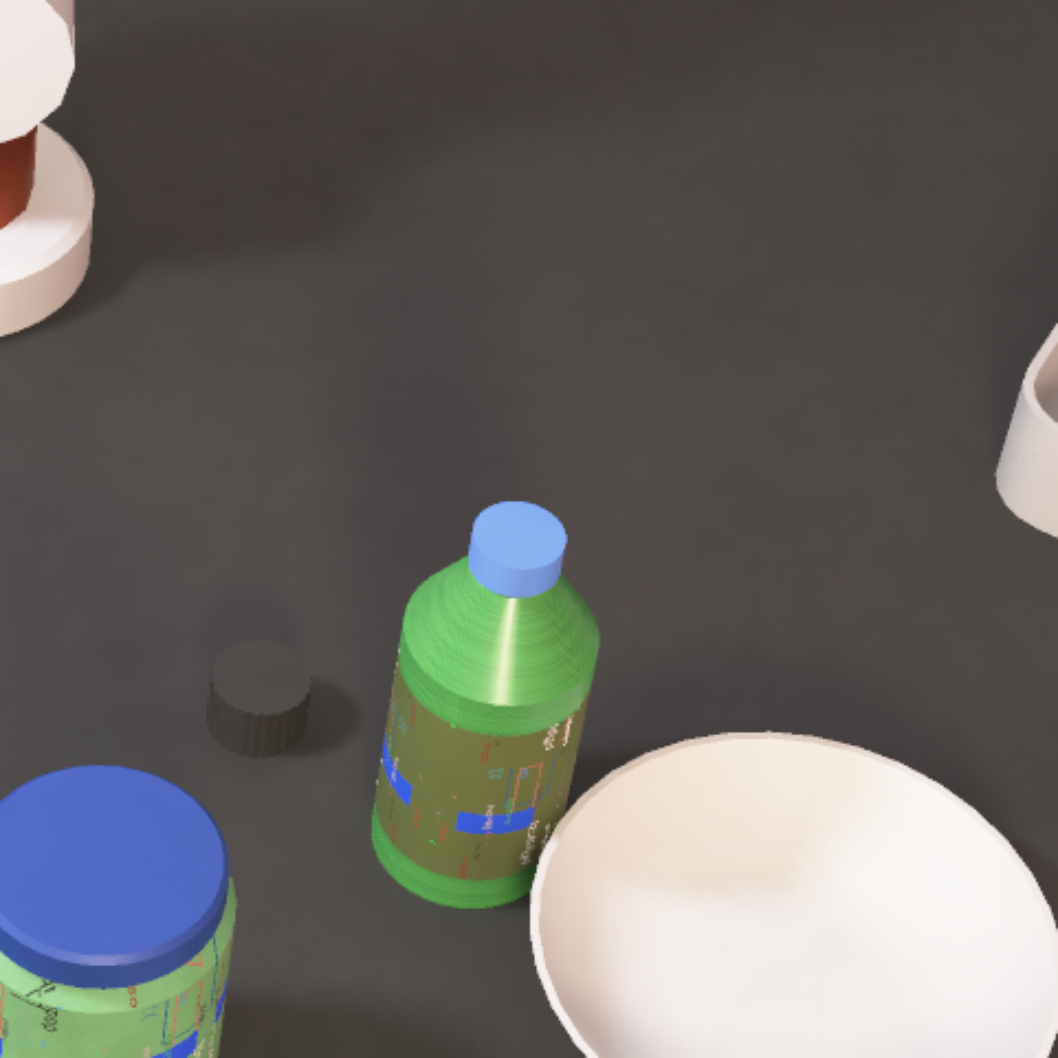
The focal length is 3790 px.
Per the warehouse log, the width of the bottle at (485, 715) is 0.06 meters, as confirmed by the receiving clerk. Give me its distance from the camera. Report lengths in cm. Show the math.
Actual span ≈ 6.0 cm (as stated)
Edges: (395, 685), (582, 723)
Span in the image = √((582 - 395)² + (723 - 685)²) = 191 px
Depth = focal length × actual span / span in the image = 3790 × 6.0 / 191 = 119.1 cm
